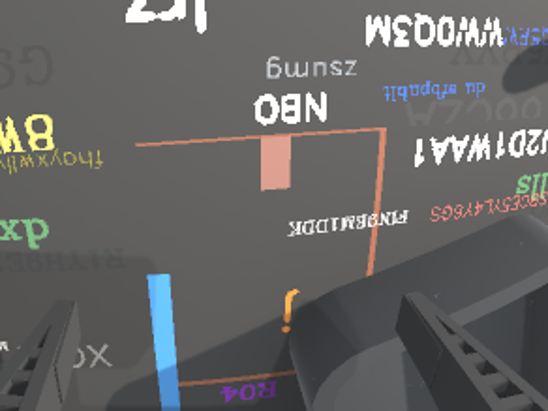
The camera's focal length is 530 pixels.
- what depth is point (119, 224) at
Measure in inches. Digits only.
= 7
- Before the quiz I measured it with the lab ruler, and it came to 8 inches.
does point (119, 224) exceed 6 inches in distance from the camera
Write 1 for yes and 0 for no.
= 1
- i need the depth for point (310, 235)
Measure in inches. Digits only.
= 9
